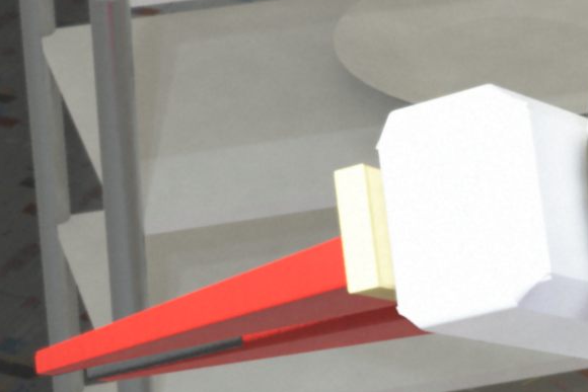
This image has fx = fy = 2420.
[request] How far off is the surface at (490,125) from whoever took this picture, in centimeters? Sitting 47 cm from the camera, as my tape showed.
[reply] 47 cm
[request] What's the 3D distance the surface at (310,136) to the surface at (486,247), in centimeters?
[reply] 137.1 cm
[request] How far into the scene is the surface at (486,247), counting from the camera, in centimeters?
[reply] 46.6 cm
